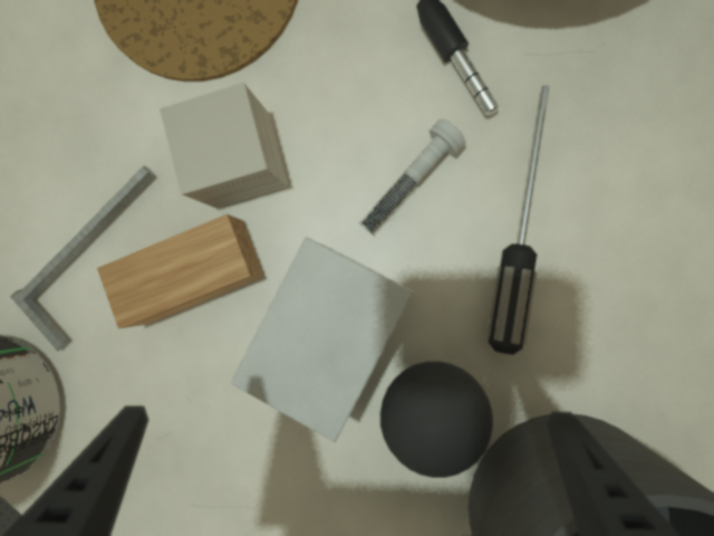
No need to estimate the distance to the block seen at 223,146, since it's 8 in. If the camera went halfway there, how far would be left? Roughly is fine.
4 in

